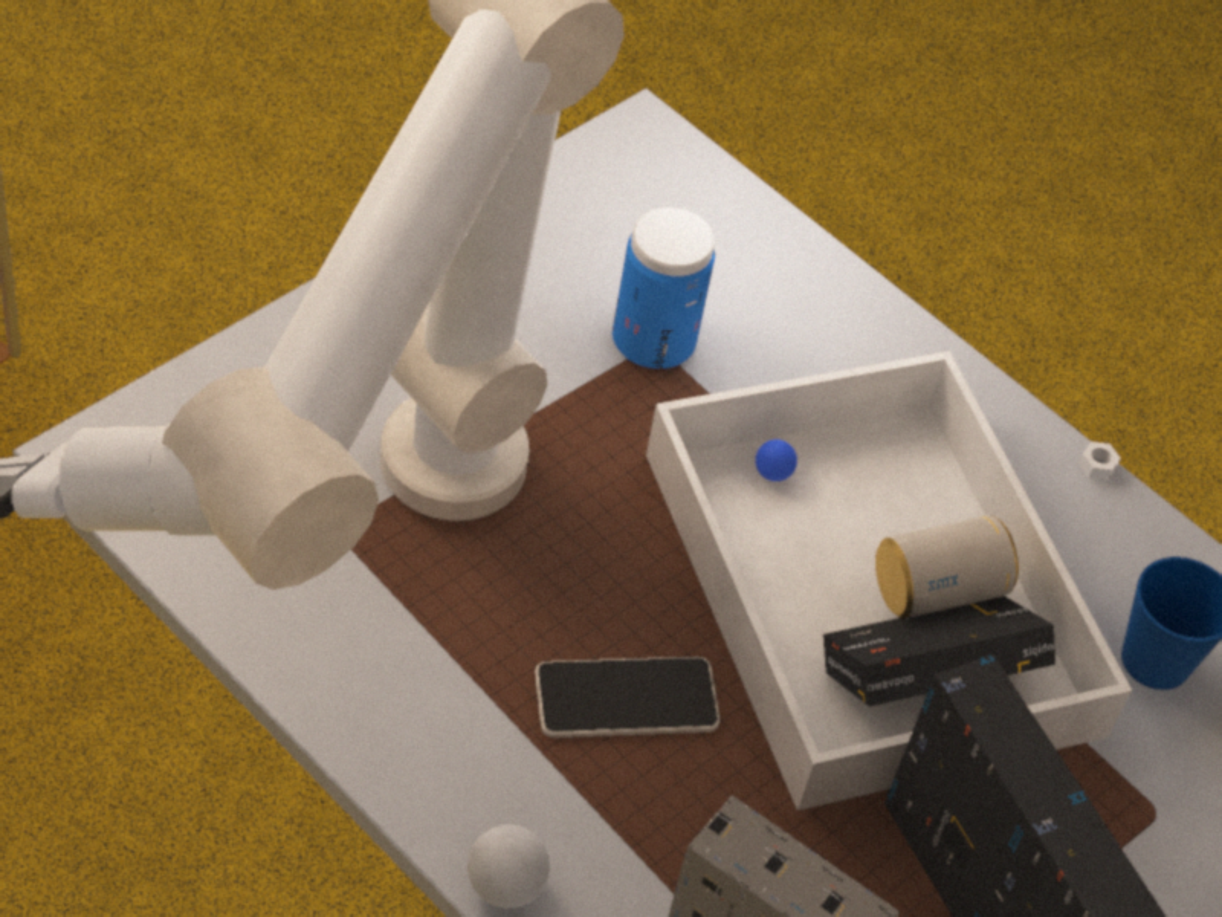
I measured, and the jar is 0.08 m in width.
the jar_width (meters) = 0.08
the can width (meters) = 0.07
